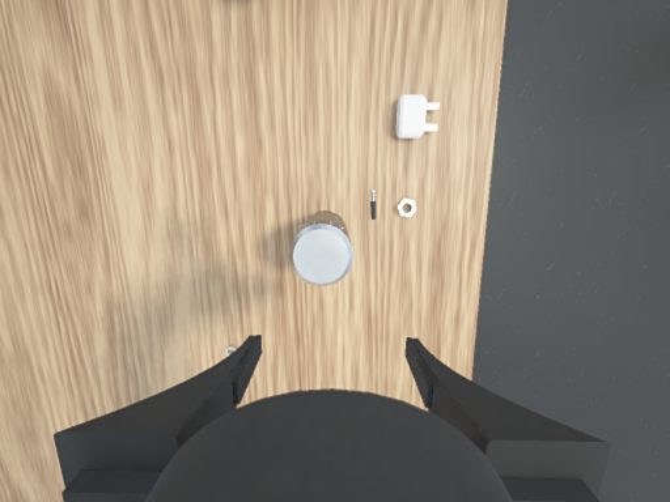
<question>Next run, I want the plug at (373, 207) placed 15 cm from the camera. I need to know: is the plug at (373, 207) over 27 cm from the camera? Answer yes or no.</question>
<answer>Yes.</answer>
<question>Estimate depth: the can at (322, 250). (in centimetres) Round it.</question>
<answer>Relative to the camera, the can at (322, 250) sits at a depth of 25 cm.</answer>
